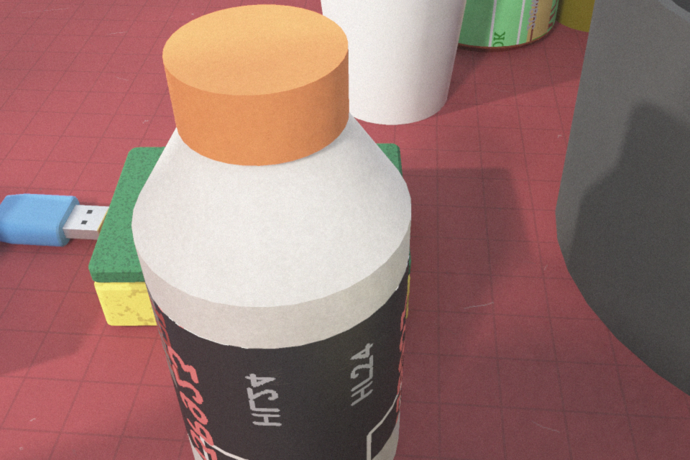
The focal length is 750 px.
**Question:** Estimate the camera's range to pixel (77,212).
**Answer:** approximately 249mm

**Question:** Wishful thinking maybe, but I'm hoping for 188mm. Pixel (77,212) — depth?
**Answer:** approximately 249mm

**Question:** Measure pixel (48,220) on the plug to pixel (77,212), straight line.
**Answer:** approximately 10mm

